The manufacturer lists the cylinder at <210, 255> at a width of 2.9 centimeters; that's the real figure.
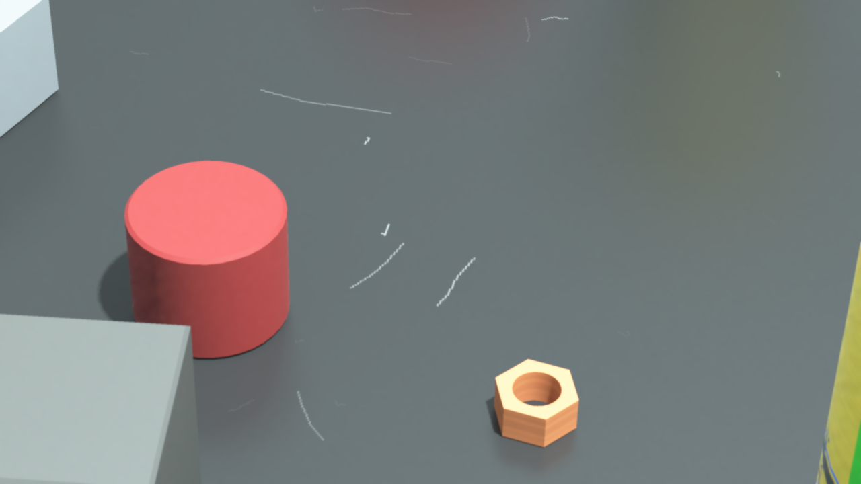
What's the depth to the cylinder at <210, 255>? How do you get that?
Physical size = 2.9 cm (from the question)
Endpoints: (128, 262), (288, 256)
Size in the image = √((288 − 128)² + (262 − 256)²) = 160 px
Focal length ≈ 2260 px
Depth = focal length × physical size / size in the image = 2260 × 2.9 / 160 = 41.0 cm
